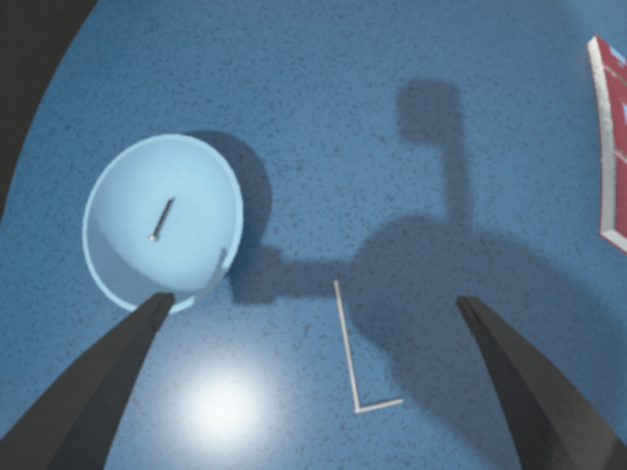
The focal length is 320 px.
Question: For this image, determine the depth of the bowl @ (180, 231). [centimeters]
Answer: 17.1 centimetres from the camera.

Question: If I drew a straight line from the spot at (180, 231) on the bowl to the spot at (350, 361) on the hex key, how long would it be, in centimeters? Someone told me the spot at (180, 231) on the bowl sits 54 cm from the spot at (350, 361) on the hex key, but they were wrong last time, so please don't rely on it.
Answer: Estimated: 11.9 centimetres.

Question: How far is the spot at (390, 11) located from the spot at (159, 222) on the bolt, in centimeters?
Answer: My estimate is 23.4 centimetres.

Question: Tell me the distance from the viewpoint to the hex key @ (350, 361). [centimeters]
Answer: I'd estimate 16.1 centimetres.

